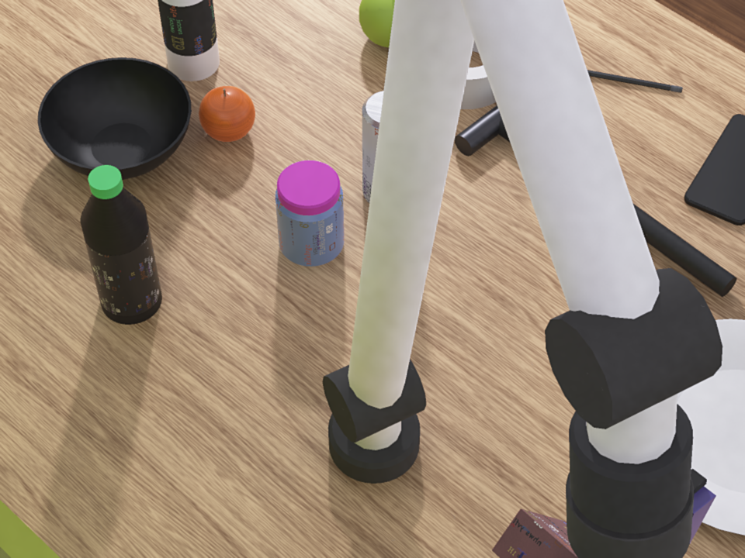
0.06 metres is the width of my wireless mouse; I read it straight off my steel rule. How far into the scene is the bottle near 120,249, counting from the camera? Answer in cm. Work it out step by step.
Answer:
True span ≈ 6.1 cm
Edge pixels: (88, 251), (150, 237)
Apparent span = √((150 - 88)² + (251 - 237)²) = 64 px
Focal length ≈ 1510 px
Distance from the camera = focal length · true span / apparent span = 1510 · 6.1 / 64 = 143.9 cm
